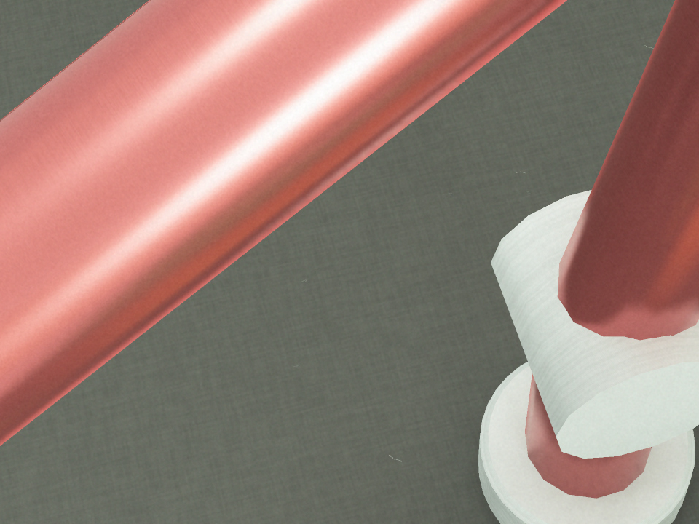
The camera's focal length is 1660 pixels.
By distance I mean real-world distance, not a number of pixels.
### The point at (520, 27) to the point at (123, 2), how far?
about 64.8 cm

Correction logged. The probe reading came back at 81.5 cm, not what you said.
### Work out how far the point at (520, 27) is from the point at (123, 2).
81.5 cm

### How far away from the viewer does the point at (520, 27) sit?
about 48.7 cm

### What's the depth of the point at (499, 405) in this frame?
about 103 cm

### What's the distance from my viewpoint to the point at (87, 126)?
about 47.1 cm

